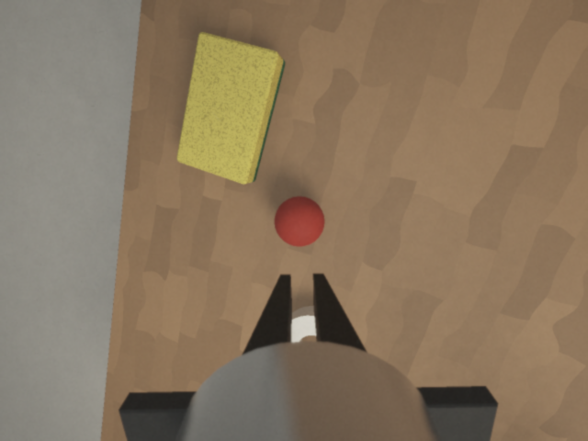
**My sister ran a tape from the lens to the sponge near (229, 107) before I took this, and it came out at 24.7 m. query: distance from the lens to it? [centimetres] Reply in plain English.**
Roughly 24.7 cm. The 24.7 m figure must have the wrong number or unit.

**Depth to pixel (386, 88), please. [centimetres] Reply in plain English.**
Depth: 23.8 cm.

